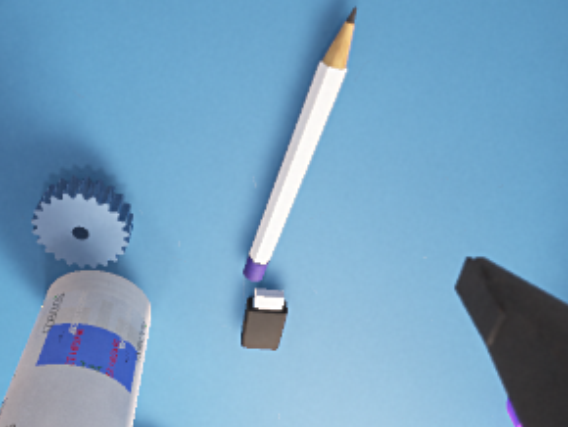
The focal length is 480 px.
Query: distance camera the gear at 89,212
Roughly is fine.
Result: 0.21 m
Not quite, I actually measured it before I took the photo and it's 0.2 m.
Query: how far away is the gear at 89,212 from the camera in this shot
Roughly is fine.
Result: 0.2 m
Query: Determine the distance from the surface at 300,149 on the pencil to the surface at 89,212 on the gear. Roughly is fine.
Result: 0.09 m
